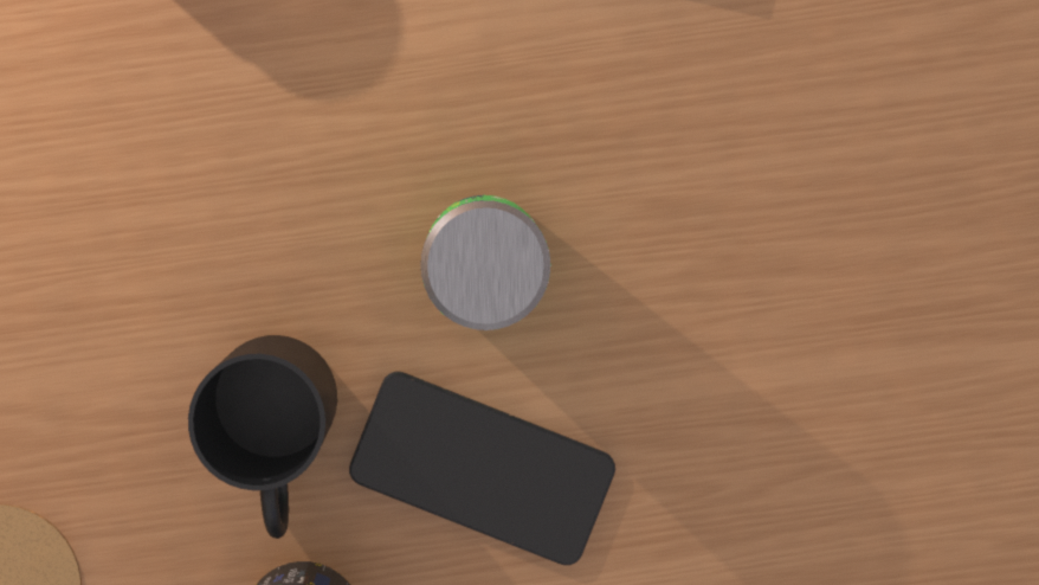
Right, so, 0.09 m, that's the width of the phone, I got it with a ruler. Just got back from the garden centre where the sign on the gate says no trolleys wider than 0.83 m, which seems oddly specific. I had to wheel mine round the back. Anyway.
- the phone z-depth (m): 1.55
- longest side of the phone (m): 0.19
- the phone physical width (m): 0.09
